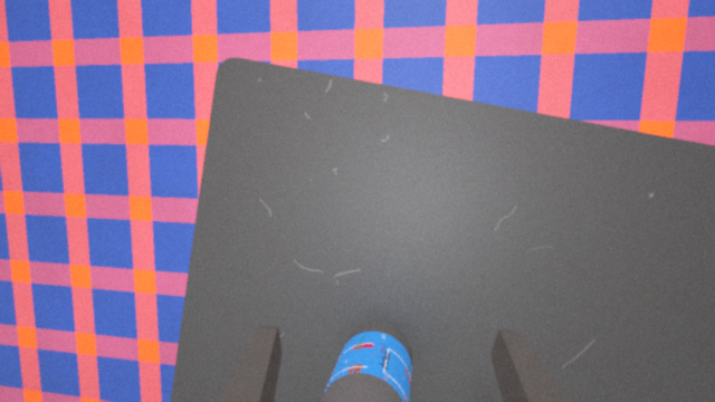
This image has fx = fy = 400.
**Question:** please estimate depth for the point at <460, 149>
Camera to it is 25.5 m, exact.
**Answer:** It looks closer to 25.5 cm, so I'd double-check that 25.5 m.

